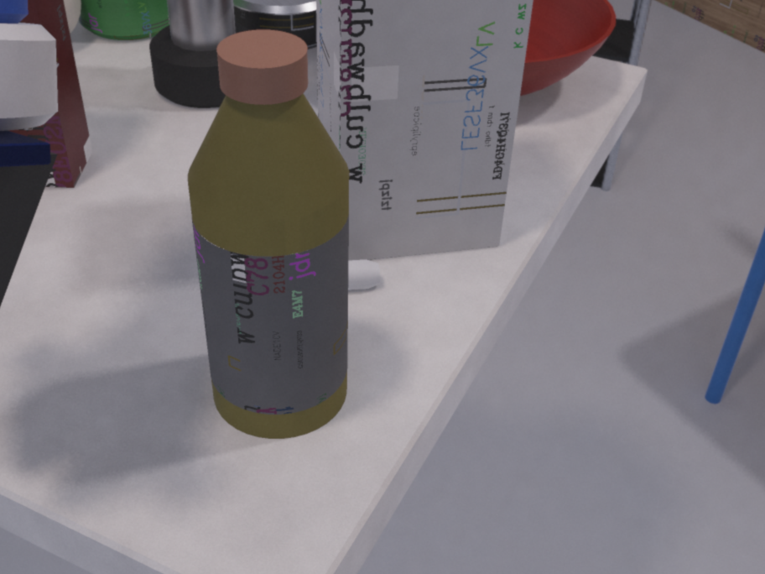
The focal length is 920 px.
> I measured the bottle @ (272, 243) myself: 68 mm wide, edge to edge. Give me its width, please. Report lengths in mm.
68 mm
